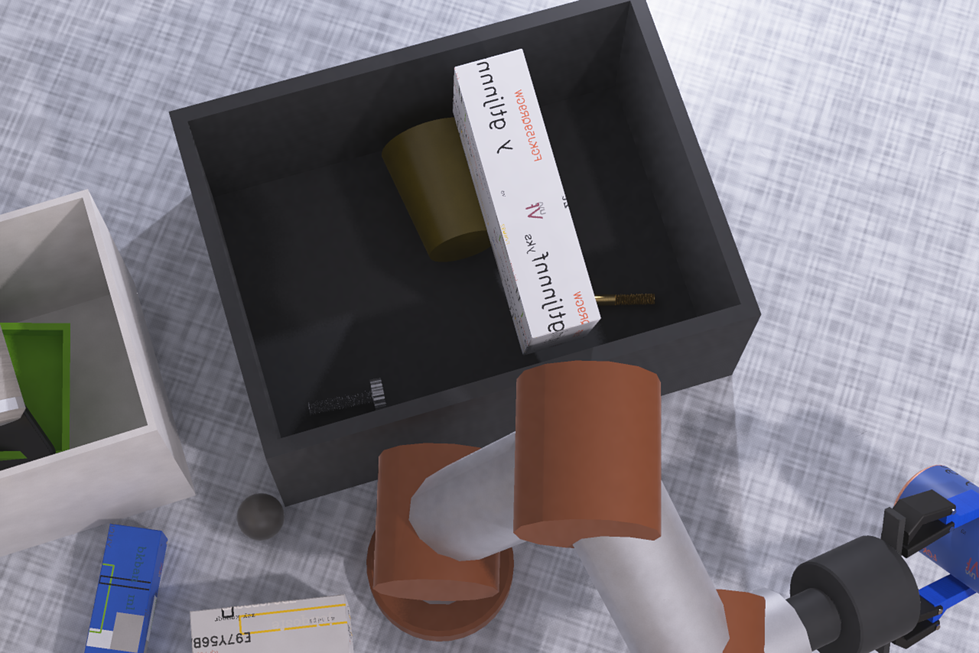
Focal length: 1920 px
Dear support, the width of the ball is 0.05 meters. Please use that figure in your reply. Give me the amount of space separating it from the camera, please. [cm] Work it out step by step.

True size ~ 5.0 cm (given)
Endpoints: (236, 516), (284, 516)
Apparent size = 284 - 236 = 48 px
Depth = focal length * true size / apparent size = 1920 * 5.0 / 48 = 200.0 cm
